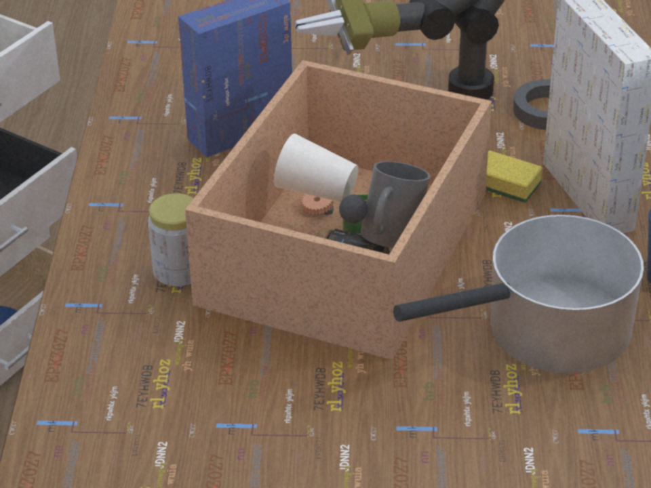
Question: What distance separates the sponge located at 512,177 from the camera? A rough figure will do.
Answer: Depth: 247 centimetres.

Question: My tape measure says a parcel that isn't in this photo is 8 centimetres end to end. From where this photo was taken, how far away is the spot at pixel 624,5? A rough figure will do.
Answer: Somewhere near 293 centimetres.

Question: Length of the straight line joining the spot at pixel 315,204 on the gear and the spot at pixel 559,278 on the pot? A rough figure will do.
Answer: I'd say 38 centimetres.

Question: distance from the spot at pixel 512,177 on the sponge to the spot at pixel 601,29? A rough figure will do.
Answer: I get 29 centimetres.

